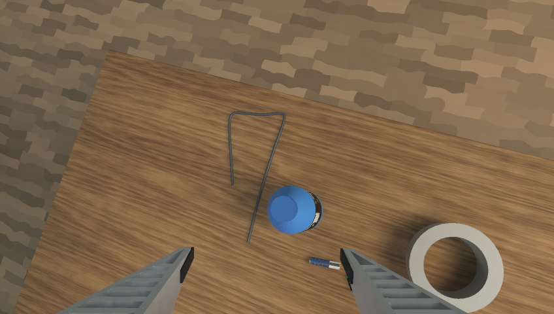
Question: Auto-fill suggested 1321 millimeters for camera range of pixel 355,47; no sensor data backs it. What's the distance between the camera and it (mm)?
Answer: 1301 mm

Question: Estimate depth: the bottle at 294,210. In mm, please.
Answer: 433 mm

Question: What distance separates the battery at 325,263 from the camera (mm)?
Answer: 552 mm

